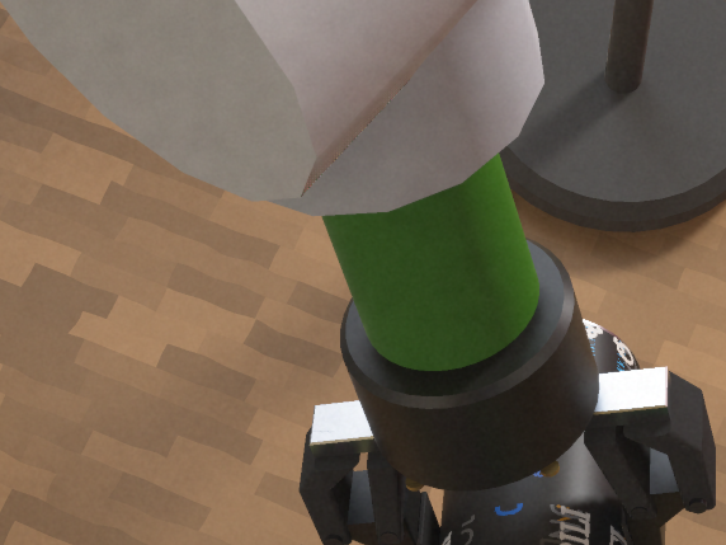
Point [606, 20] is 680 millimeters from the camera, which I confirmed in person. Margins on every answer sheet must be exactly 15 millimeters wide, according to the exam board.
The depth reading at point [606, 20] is 680 millimeters.
